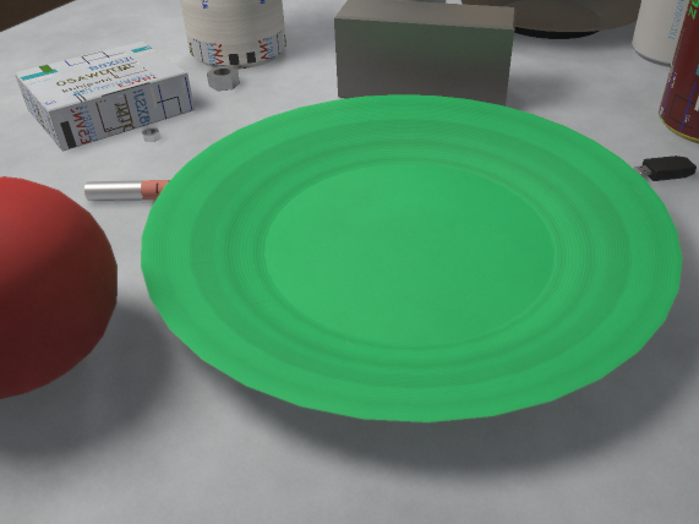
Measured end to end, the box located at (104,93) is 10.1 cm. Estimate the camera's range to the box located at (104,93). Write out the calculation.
Real size = 10.1 cm (given)
Opposite edges: (31, 113), (187, 74)
Size in pixels = √((187 - 31)² + (113 - 74)²) = 161 px
Focal length ≈ 640 px
Distance from the camera = focal length · real size / size in pixels = 640 · 10.1 / 161 = 40.1 cm
